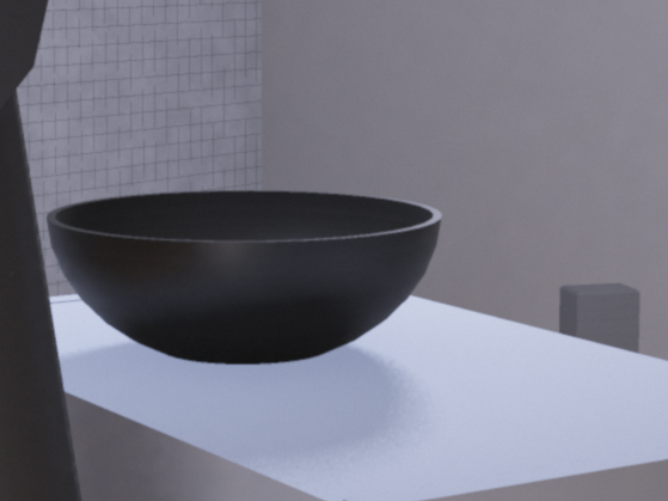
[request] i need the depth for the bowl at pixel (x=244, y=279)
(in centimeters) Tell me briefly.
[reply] Maybe 70.8cm.
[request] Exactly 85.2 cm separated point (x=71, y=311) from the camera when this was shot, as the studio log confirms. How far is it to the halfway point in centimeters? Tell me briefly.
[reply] That would be 42.6cm.
